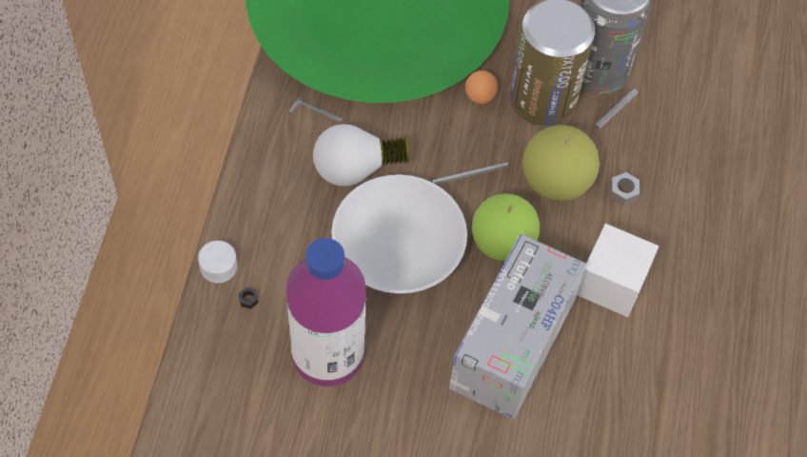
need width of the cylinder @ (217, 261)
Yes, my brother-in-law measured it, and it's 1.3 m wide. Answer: About 1.3 inches, going by the photo. Is 1.3 m a typo?
